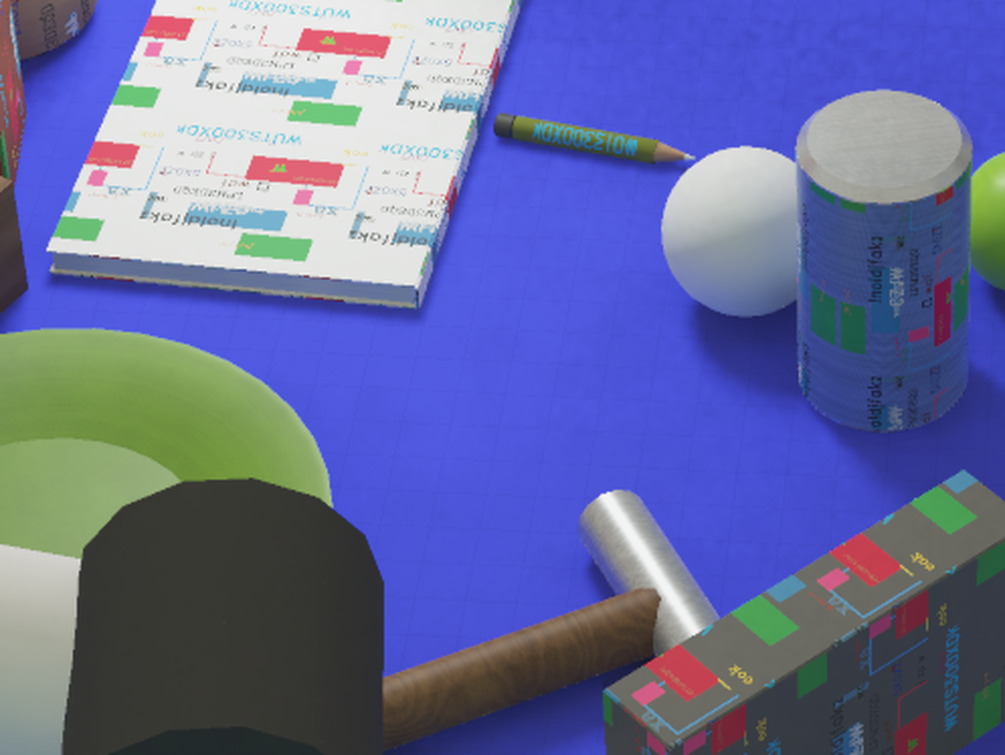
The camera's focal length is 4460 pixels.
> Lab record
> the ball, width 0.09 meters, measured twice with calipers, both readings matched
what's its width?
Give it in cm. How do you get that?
Physical span = 9.0 cm (given)
So the width is 9.0 cm.
